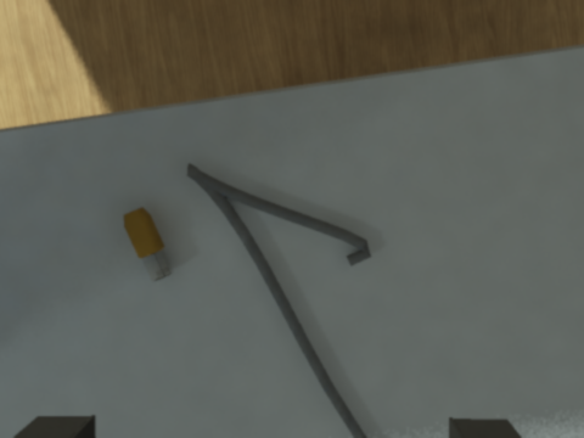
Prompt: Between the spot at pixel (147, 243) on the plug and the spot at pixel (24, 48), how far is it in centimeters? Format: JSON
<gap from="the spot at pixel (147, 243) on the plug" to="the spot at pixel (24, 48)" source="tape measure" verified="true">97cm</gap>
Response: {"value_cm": 97}

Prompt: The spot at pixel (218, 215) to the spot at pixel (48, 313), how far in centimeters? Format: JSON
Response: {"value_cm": 14}

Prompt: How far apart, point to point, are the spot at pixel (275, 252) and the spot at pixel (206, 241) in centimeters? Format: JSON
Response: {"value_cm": 4.8}

